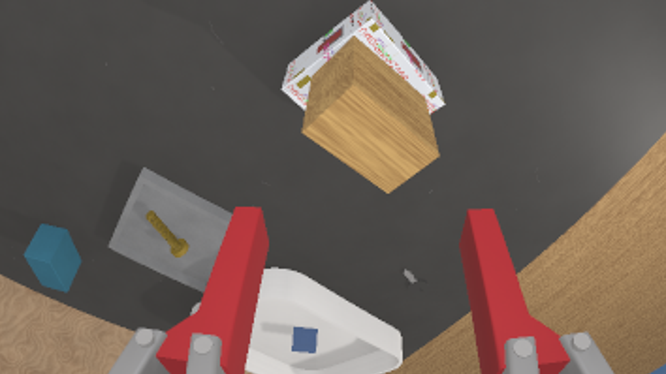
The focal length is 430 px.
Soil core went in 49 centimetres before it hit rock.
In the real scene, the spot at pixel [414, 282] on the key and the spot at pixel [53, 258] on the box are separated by 46 centimetres, point to point.
